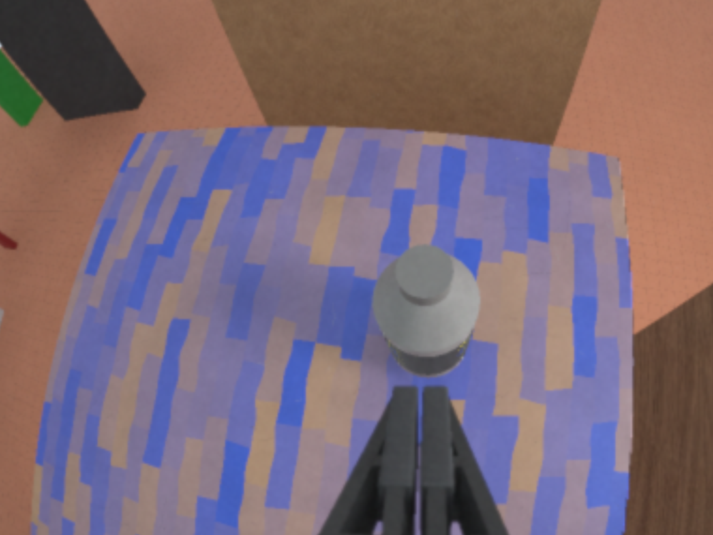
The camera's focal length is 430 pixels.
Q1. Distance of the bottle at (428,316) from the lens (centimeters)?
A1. 23

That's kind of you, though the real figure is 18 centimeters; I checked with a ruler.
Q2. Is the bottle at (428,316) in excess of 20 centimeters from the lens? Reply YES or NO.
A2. NO

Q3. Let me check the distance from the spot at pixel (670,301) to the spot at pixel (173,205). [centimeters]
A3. 104

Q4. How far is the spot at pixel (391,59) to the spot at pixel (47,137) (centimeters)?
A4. 175

